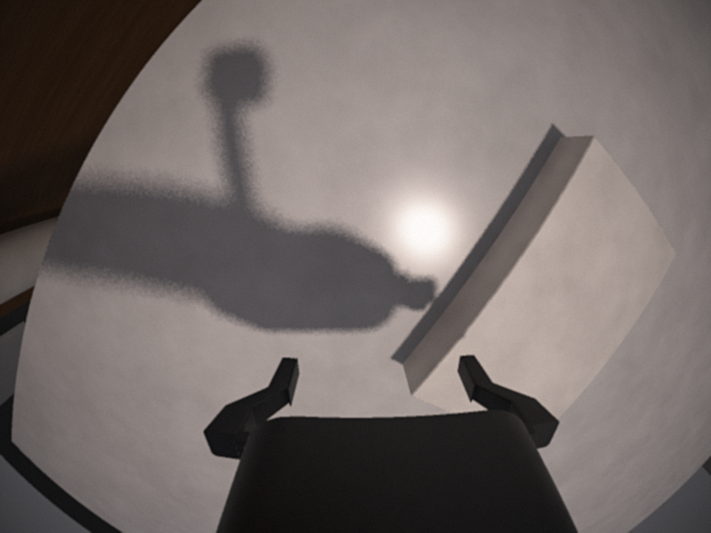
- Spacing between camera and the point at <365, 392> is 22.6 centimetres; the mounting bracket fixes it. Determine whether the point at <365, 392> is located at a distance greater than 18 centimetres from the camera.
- yep
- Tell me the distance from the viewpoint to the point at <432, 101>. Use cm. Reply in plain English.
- 16.9 centimetres.
